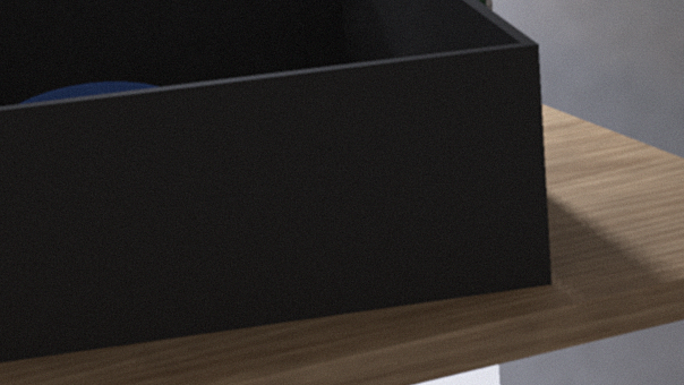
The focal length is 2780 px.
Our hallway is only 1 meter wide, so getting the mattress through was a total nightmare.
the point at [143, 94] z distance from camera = 1.81 meters
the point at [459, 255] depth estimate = 1.89 meters
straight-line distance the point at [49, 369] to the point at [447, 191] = 0.29 meters
